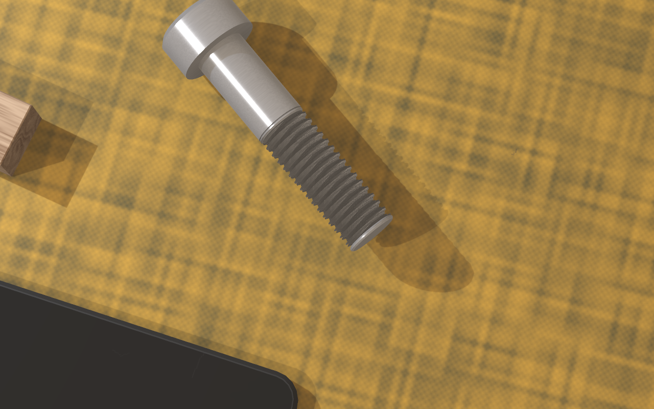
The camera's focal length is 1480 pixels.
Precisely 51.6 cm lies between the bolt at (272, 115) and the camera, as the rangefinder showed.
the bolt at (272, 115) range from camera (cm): 51.6
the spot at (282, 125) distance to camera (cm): 51.7
